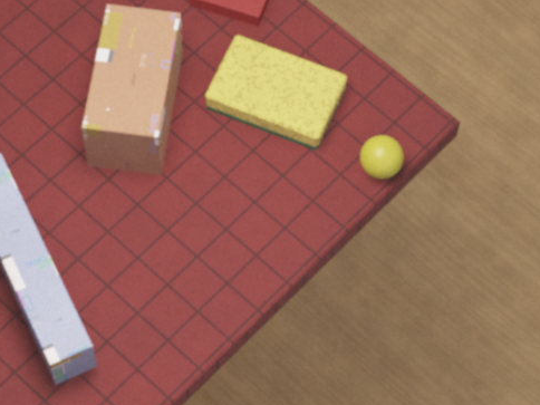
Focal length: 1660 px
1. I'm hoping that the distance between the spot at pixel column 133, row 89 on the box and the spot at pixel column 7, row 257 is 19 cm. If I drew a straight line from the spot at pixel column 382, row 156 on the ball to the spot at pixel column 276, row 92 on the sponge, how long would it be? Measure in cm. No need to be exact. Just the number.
12
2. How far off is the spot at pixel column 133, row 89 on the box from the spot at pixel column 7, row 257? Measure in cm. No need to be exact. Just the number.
18
